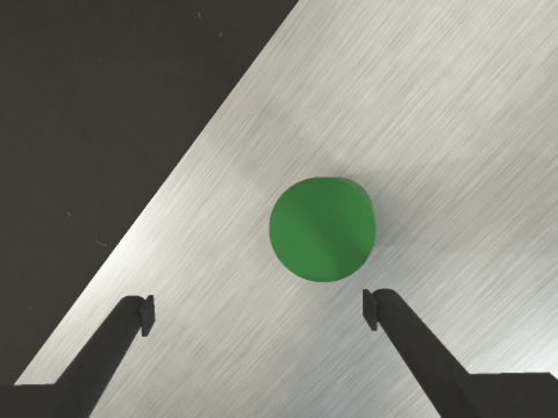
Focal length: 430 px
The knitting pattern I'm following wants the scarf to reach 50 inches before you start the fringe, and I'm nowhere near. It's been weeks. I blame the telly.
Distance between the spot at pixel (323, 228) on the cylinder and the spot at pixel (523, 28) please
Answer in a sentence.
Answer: The distance is about 6.3 inches.
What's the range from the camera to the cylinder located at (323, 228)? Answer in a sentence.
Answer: It's 7 inches away.
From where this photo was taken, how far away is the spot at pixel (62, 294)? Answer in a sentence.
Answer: I'd estimate 12.1 inches.
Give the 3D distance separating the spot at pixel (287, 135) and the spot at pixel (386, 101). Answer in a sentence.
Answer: It comes to 2.4 inches.
